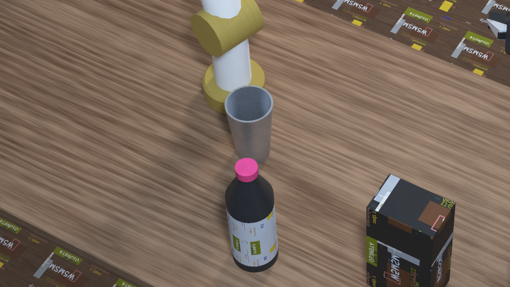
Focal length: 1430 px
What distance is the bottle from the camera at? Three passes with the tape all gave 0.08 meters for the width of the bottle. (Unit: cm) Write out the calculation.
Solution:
Actual size = 8.0 cm (from the question)
Edges: (228, 217), (274, 212)
Size in pixels = √((274 − 228)² + (217 − 212)²) = 46 px
Distance = focal length × actual size ÷ size in pixels = 1430 × 8.0 ÷ 46 = 248.7 cm
